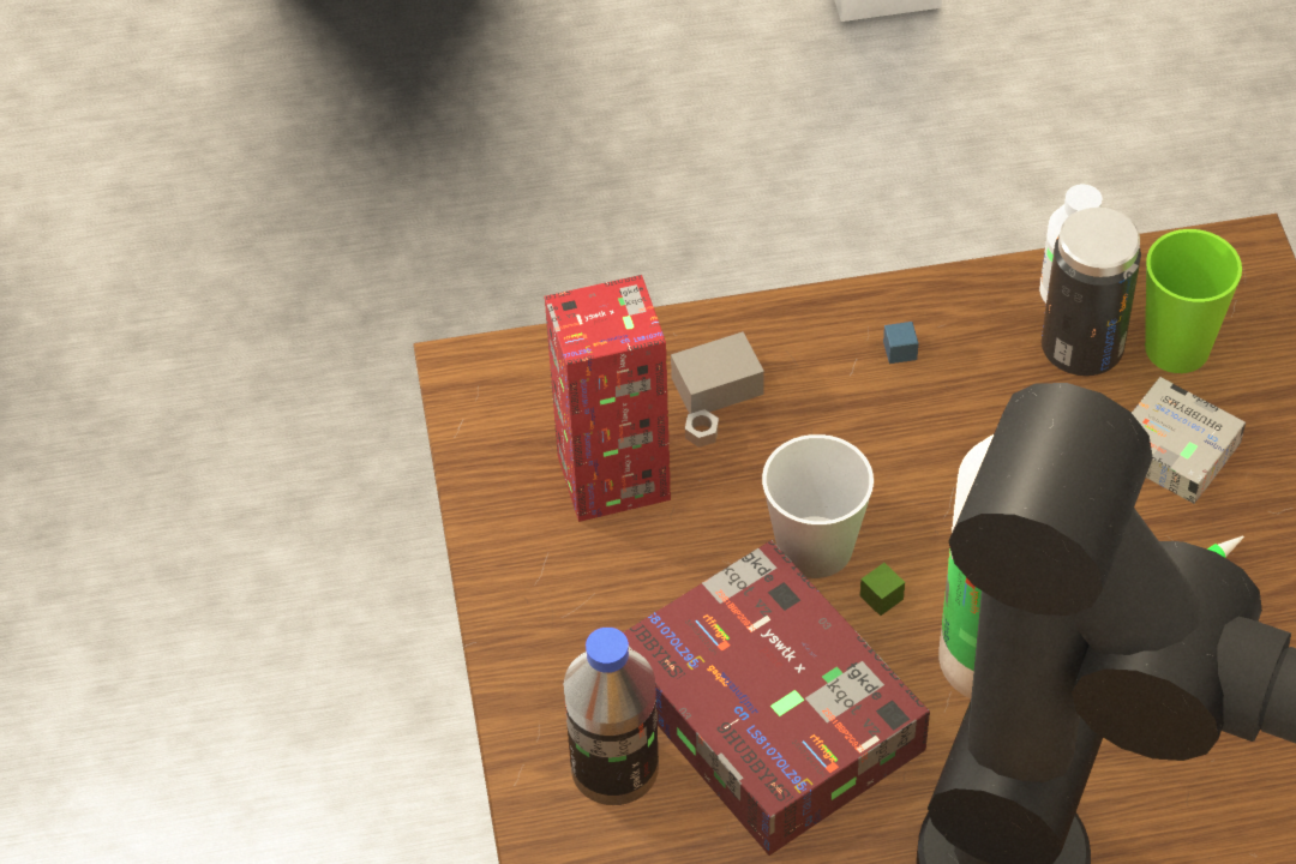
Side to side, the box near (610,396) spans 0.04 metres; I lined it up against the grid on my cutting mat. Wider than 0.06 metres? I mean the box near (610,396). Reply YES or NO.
NO
